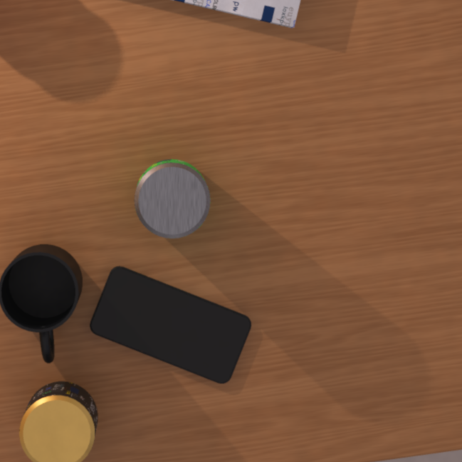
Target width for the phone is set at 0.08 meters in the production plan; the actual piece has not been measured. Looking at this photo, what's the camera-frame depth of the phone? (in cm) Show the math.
True size ≈ 7.4 cm
Opposite edges: (157, 358), (184, 290)
Size in pixels = √((184 - 157)² + (358 - 290)²) = 73 px
Focal length ≈ 2140 px
Depth = focal length · true size / size in pixels = 2140 · 7.4 / 73 = 216.9 cm
